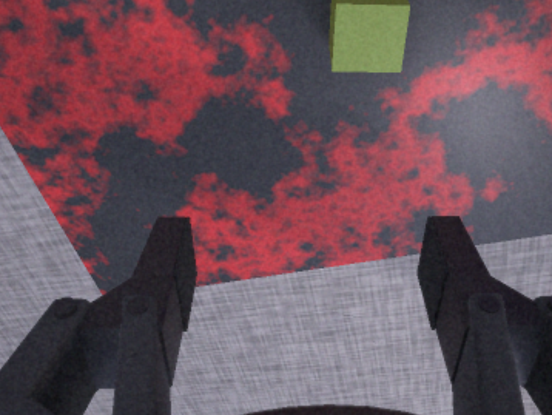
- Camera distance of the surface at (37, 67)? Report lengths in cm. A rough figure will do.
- Around 28 cm.
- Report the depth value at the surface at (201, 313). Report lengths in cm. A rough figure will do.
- Around 40 cm.
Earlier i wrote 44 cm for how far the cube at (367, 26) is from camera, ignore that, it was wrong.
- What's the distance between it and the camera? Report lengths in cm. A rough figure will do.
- Around 23 cm.
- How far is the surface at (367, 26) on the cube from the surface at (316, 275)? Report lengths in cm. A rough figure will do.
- Around 19 cm.
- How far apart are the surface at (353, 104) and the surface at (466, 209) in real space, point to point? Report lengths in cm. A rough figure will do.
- Around 10 cm.
